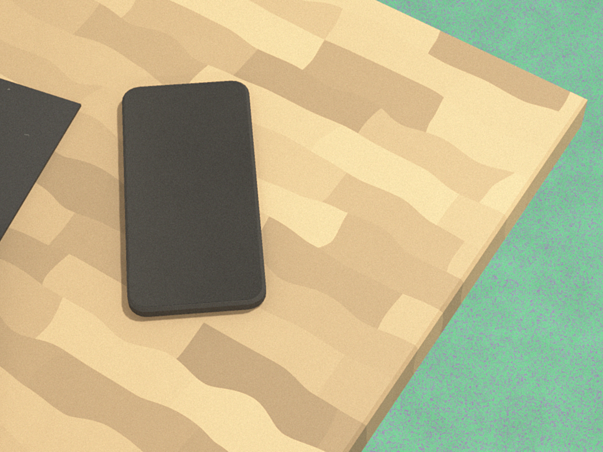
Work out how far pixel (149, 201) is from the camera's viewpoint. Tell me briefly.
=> I'd say 804 millimetres.
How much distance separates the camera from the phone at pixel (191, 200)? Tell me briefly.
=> The camera is 805 millimetres from the phone at pixel (191, 200).
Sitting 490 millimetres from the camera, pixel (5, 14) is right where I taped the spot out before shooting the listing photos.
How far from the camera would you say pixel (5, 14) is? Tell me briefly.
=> It's 490 millimetres away.
